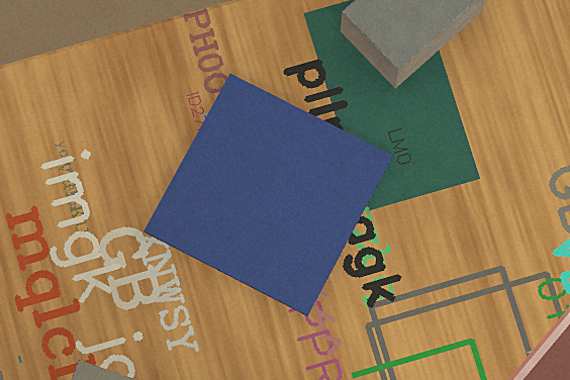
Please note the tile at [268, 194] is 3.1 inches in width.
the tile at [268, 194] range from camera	43.6 inches
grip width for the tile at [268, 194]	3.1 inches
